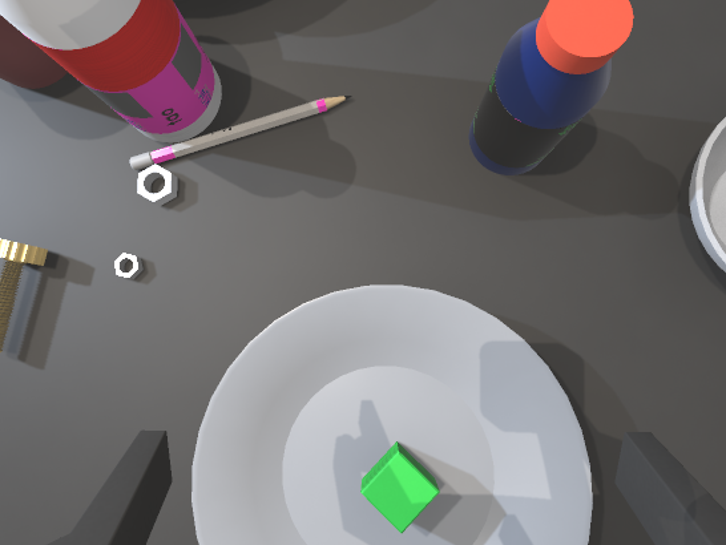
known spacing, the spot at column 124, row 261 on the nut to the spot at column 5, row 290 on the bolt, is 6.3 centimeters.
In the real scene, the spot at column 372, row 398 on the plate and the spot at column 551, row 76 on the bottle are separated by 18 centimeters, point to point.
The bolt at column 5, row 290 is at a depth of 30.2 centimeters.
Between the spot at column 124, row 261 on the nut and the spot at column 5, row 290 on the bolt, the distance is 6.3 centimeters.
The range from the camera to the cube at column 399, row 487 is 27.4 centimeters.
